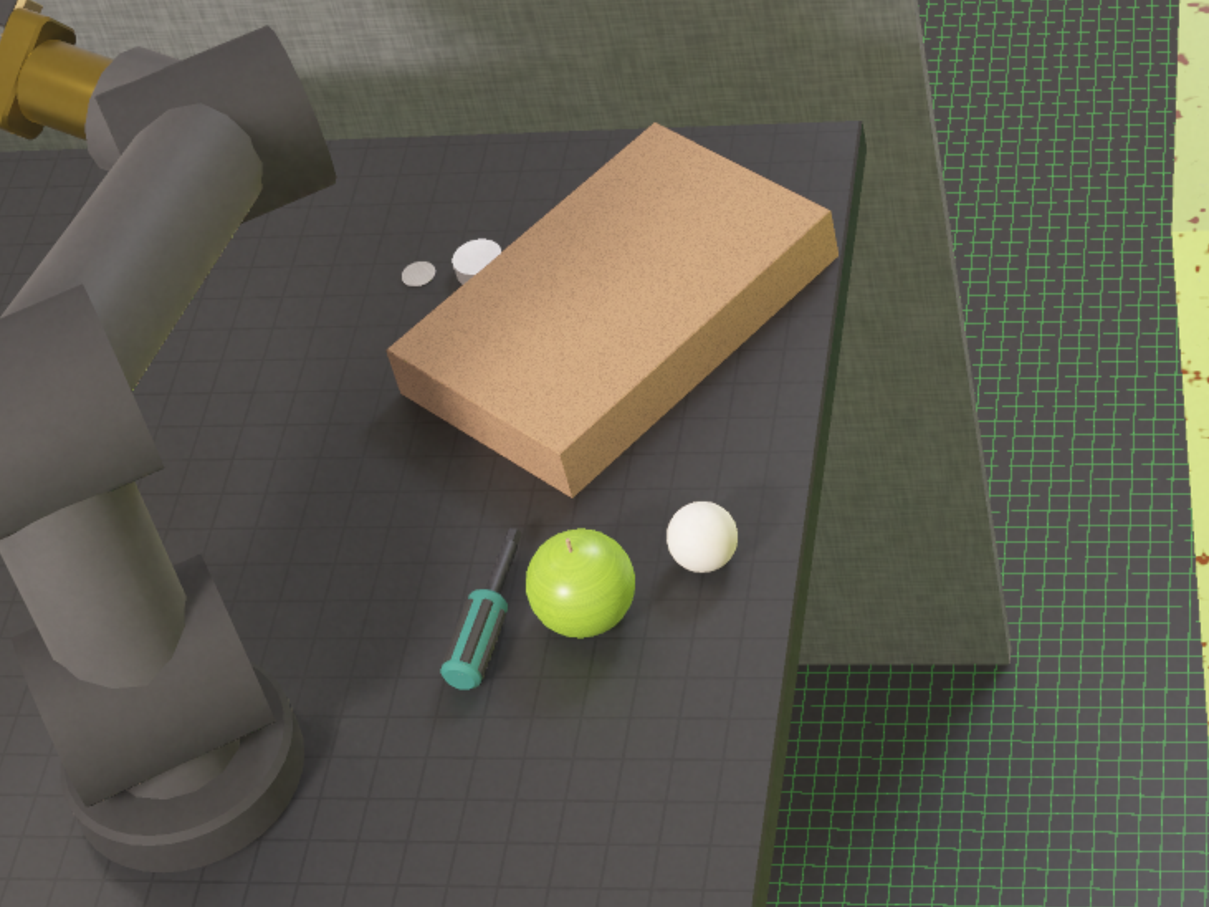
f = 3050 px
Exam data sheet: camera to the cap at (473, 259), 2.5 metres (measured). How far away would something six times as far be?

15 metres.

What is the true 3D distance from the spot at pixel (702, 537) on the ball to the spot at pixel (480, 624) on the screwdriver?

Approximately 0.17 metres.

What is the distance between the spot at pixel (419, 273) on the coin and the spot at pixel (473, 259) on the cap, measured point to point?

Approximately 0.05 metres.

